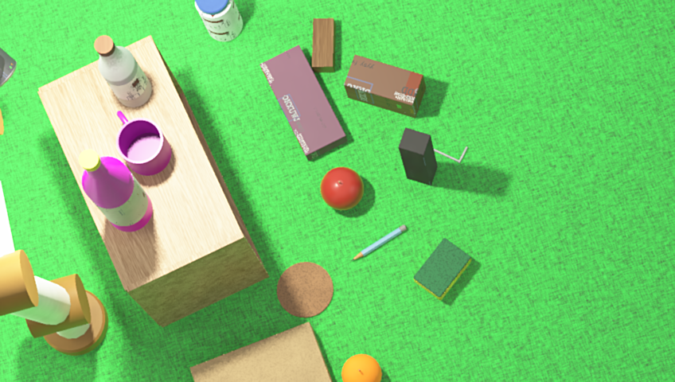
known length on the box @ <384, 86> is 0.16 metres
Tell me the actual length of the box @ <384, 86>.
0.16 metres
